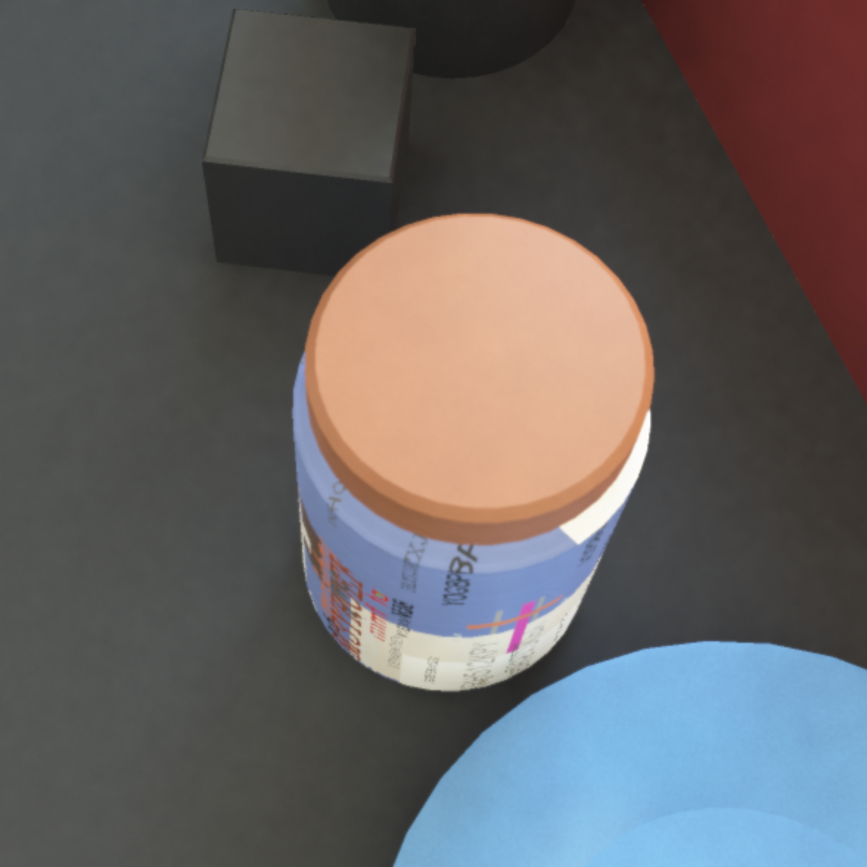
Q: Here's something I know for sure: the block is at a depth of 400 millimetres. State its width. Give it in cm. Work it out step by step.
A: Distance = 40.0 cm, as given
Edges: (208, 133), (404, 155)
Apparent size = √((404 - 208)² + (155 - 133)²) = 197 px
Focal length ≈ 1470 px
Actual size = distance × apparent size / focal length = 40.0 × 197 / 1470 = 5.4 cm
